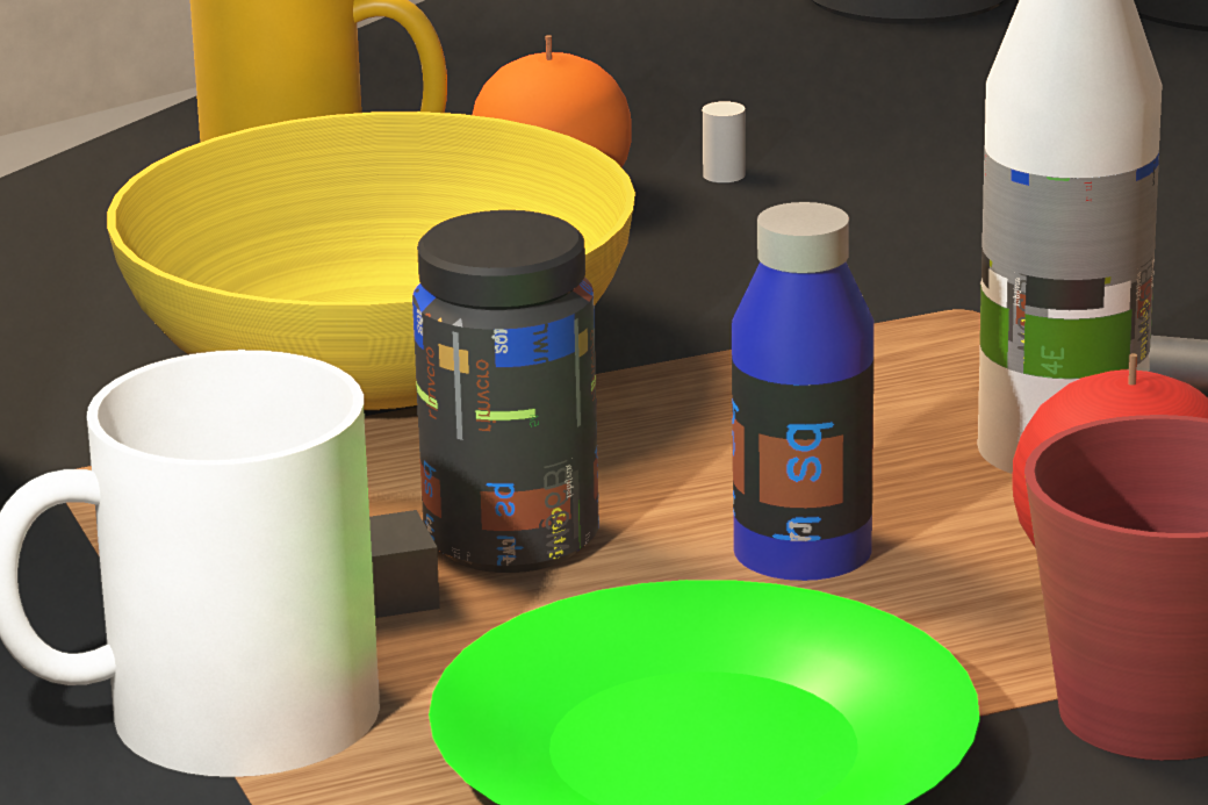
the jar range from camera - 48.8 inches
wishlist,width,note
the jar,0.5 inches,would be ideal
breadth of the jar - 2.4 inches
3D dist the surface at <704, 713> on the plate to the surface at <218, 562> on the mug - 6.5 inches
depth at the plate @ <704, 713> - 46.2 inches
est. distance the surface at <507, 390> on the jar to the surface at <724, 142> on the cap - 15.1 inches
